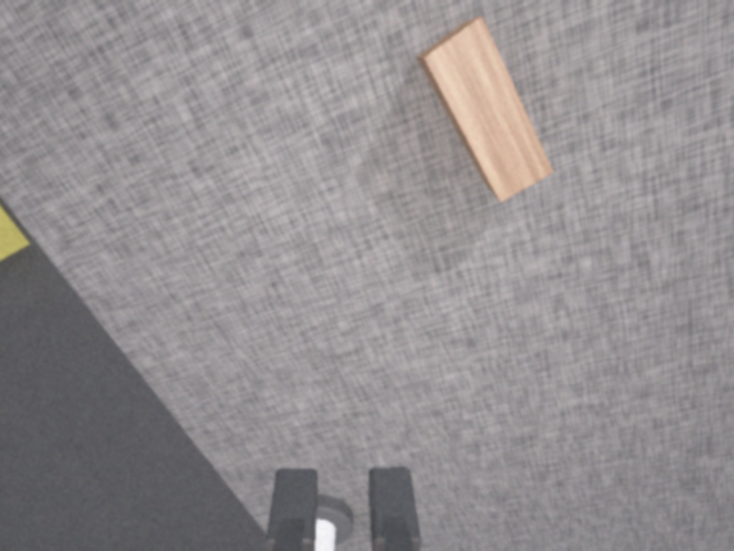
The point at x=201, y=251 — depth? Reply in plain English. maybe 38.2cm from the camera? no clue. The depth of the point at x=201, y=251 is 39.6cm.
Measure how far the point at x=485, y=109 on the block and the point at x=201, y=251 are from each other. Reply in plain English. The direct distance between the point at x=485, y=109 on the block and the point at x=201, y=251 works out to 27.9cm.
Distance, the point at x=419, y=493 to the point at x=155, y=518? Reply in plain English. The distance from the point at x=419, y=493 to the point at x=155, y=518 is 193.5cm.
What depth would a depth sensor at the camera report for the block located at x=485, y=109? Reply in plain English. The camera sees the block located at x=485, y=109 at a depth of 27.9cm.
